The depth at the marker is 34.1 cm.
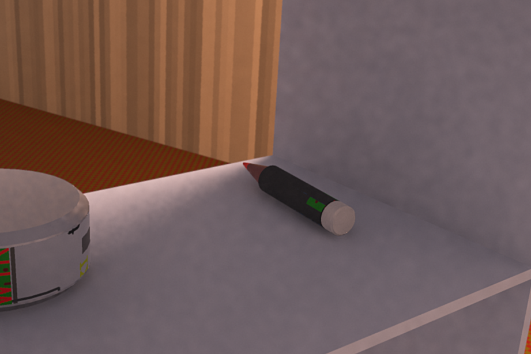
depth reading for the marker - 34.1 cm
